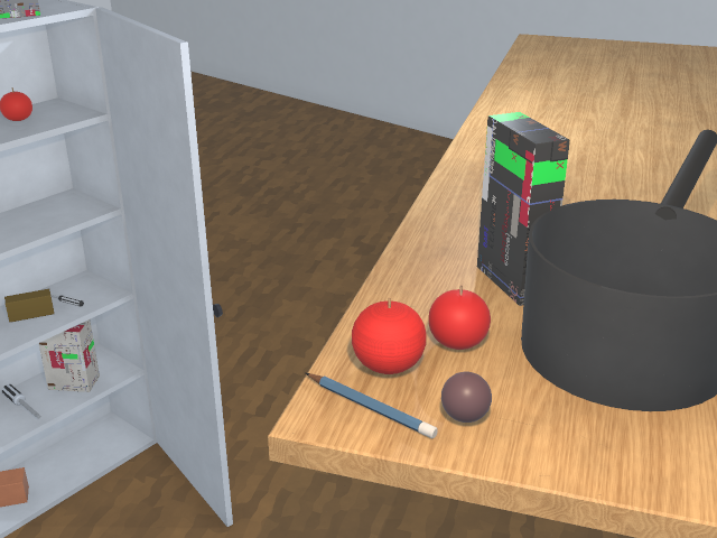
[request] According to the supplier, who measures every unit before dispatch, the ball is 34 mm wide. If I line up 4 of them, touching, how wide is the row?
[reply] That would be 136 mm.
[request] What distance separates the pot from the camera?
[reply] 591 mm.
